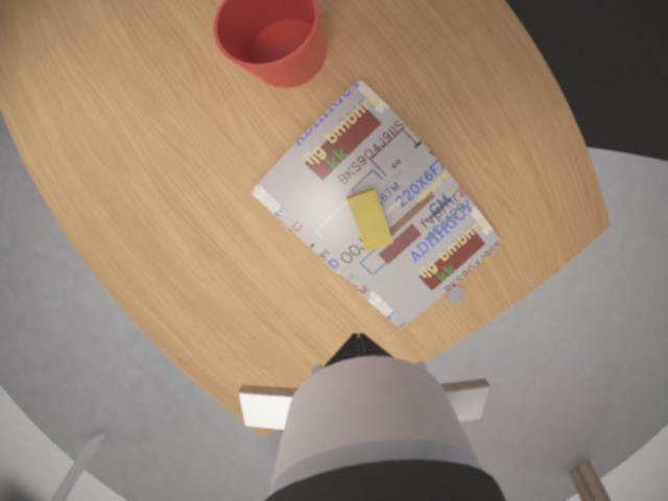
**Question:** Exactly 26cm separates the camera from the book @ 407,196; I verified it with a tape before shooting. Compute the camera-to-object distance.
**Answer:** The z-distance from the camera to the book @ 407,196 is 26cm.

